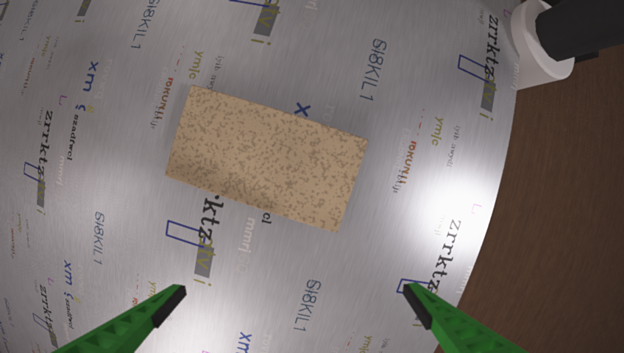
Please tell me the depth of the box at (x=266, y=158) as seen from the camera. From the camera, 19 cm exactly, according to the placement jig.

19 cm.

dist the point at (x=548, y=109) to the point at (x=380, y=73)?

151 cm.

